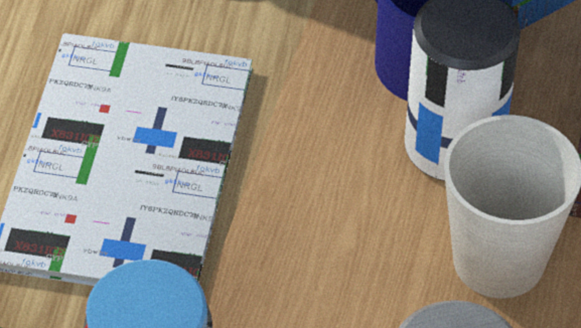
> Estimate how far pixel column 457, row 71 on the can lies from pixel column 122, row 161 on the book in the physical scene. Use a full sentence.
The straight-line distance between pixel column 122, row 161 on the book and pixel column 457, row 71 on the can is 239 mm.
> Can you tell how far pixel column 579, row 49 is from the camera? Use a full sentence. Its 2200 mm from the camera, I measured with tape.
In camera coordinates, pixel column 579, row 49 has a depth of 2200 mm.
